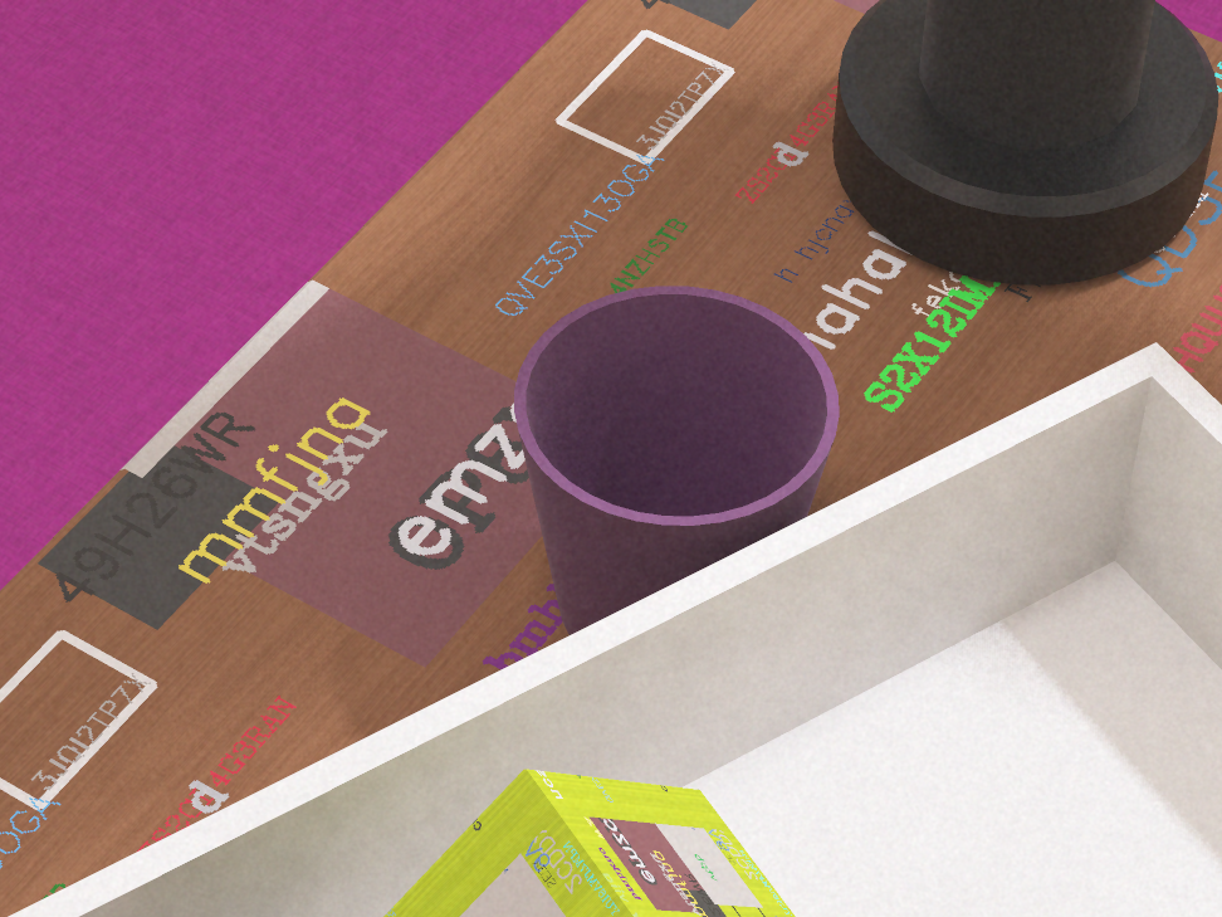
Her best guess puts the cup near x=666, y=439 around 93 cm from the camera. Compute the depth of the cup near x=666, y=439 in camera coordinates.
98.5 cm

